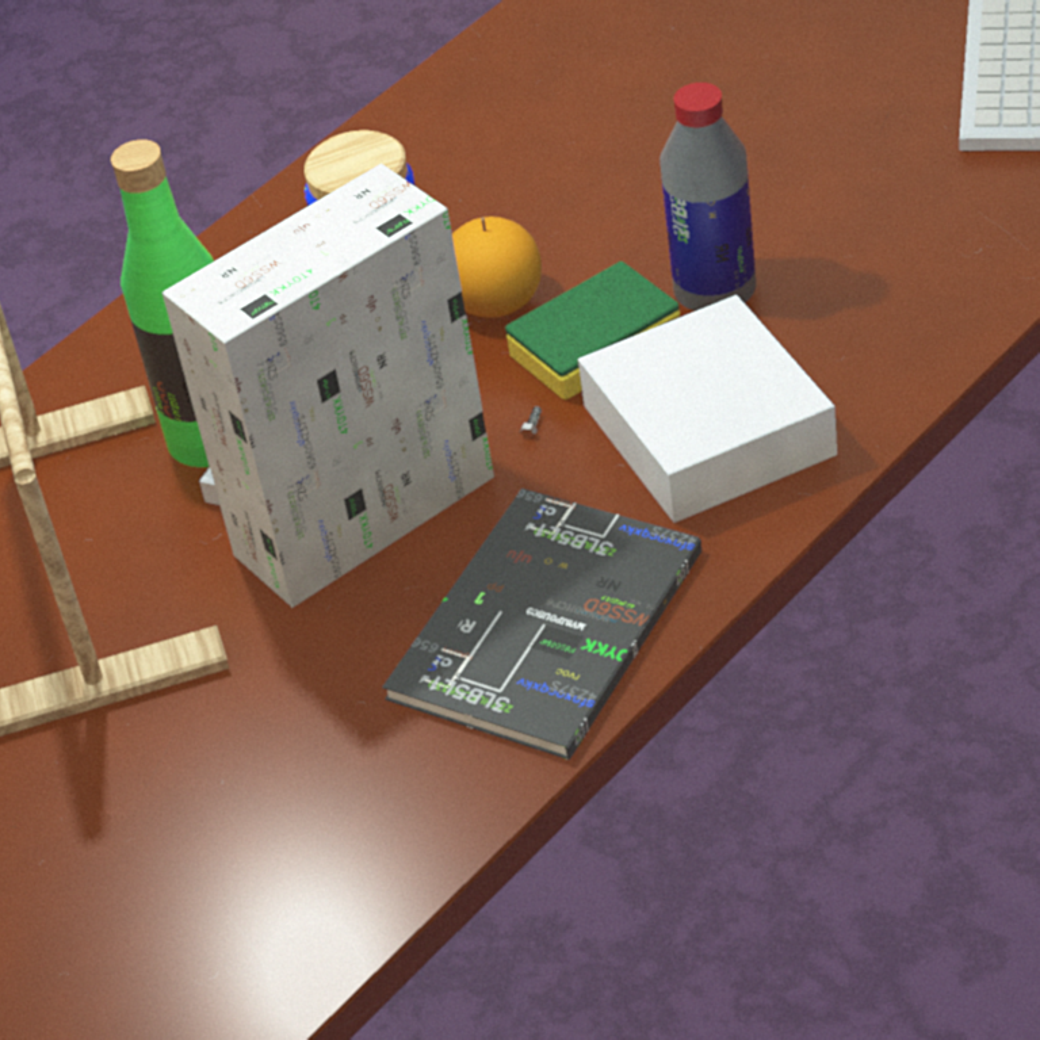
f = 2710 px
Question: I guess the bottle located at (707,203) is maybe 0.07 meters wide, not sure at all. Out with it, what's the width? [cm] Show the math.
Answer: Distance ≈ 173.8 cm
Edges: (663, 200), (750, 191)
Apparent size = √((750 − 663)² + (200 − 191)²) = 87 px
Actual size = distance × apparent size ÷ focal length = 173.8 × 87 ÷ 2710 = 5.6 cm
